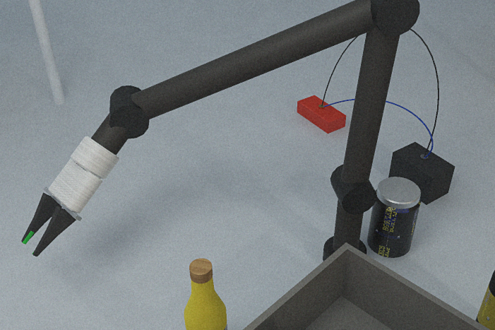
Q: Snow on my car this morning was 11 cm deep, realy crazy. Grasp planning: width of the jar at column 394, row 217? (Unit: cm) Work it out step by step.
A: Distance ≈ 103.0 cm
Endpoints: (371, 212), (416, 222)
Size in pixels = √((416 - 371)² + (222 - 212)²) = 46 px
Focal length ≈ 560 px
Actual size = distance × size in pixels / focal length = 103.0 × 46 / 560 = 8.5 cm
